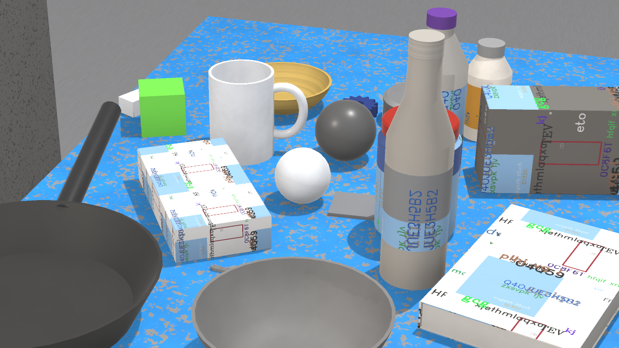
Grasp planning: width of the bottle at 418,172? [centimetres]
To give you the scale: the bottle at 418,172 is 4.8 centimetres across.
4.8 centimetres.

